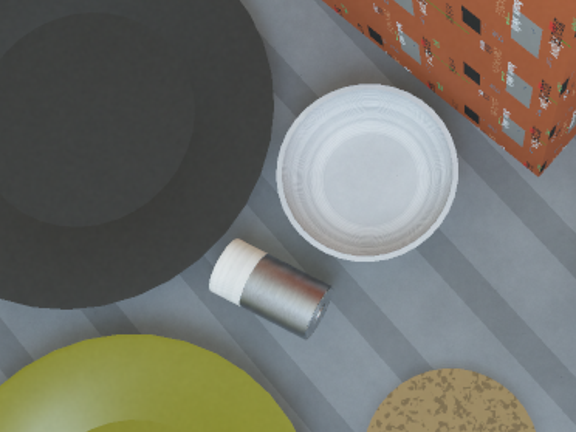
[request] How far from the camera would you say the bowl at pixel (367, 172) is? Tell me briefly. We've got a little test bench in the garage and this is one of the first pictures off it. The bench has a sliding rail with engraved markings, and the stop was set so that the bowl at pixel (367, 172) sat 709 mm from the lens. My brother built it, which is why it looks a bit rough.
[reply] It's 709 mm, as stated.
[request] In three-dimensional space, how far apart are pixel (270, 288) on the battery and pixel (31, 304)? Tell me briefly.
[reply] 157 mm
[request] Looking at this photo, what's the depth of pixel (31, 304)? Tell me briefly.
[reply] Depth: 717 mm.
